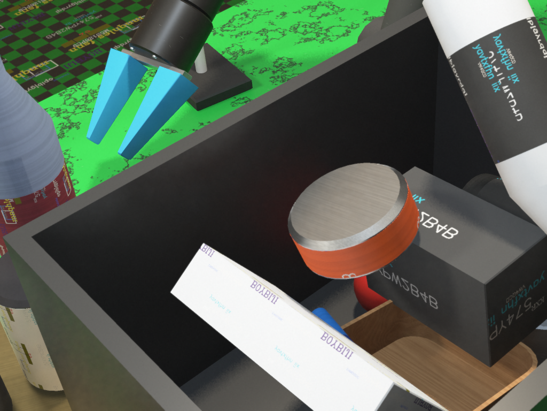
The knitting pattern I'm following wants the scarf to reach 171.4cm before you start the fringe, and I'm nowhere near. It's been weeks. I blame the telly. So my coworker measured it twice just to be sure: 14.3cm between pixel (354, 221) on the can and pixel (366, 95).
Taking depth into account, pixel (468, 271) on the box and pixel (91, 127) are 36.2cm apart.
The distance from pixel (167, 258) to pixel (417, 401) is 19.2cm.
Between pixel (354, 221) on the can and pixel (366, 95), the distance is 14.3cm.
